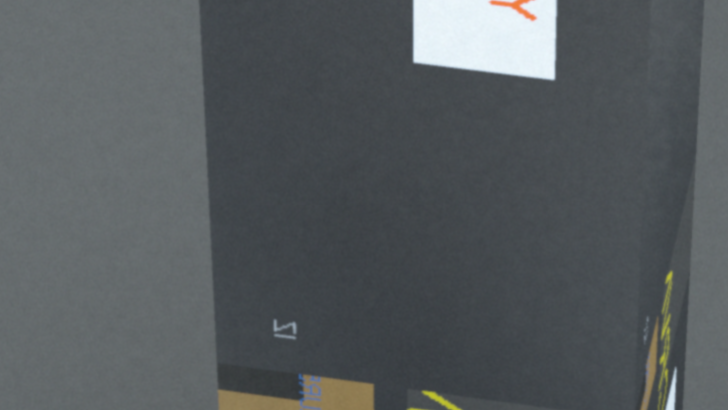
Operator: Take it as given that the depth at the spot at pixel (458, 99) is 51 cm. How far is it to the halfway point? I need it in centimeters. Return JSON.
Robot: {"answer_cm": 25.5}
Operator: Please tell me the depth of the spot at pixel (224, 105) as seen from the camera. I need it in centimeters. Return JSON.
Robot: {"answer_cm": 51.9}
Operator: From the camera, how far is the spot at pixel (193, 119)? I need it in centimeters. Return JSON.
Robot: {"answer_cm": 68.5}
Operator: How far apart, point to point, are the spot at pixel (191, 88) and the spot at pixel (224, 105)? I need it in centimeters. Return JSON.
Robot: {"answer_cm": 17.3}
